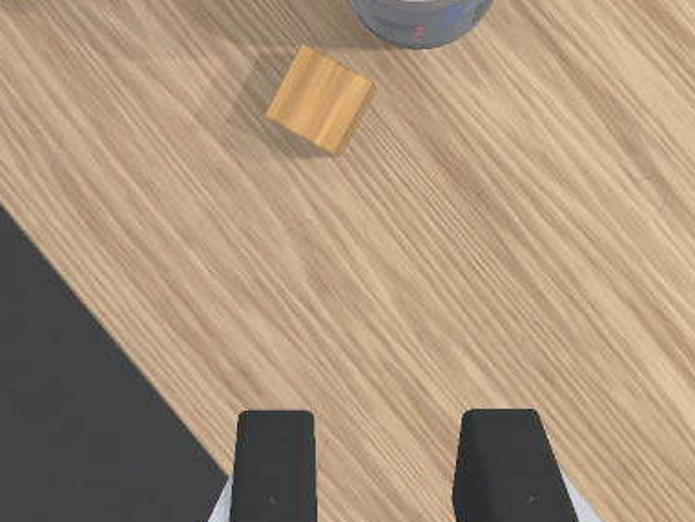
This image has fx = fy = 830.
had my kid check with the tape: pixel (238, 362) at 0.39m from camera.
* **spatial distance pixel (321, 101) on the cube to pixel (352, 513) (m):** 0.193
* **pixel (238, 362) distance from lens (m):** 0.39
